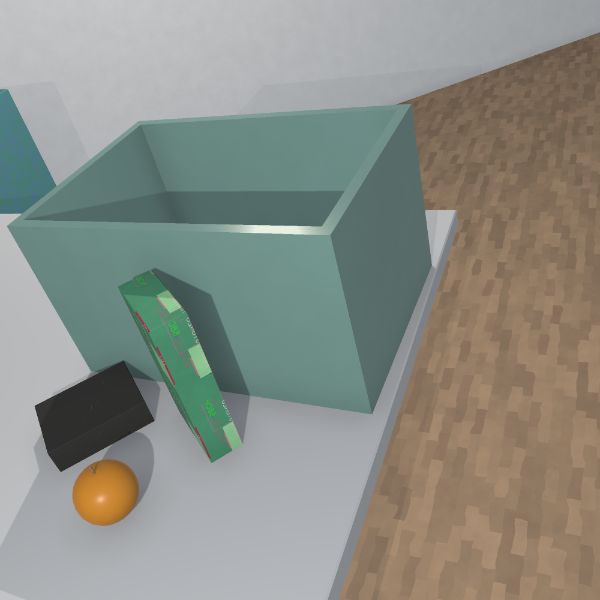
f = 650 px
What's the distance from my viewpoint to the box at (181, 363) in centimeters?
58.5 centimetres
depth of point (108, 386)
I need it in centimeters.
74.4 centimetres
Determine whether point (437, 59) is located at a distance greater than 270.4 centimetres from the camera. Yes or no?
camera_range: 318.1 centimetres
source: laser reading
Yes
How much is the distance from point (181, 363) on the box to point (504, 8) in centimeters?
316.1 centimetres
